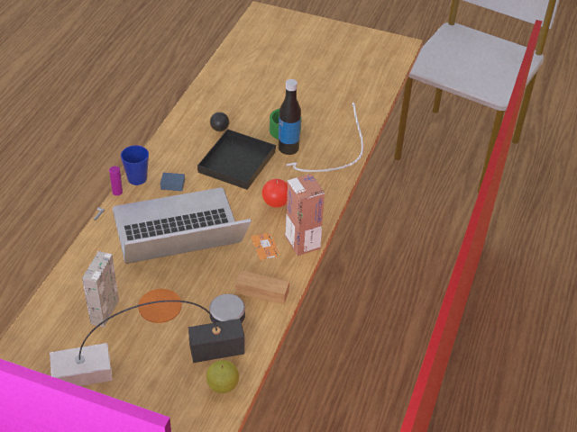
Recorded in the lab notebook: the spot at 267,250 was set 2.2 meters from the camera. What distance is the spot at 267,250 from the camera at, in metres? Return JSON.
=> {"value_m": 2.2}
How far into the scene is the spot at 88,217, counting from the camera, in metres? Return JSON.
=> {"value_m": 3.37}
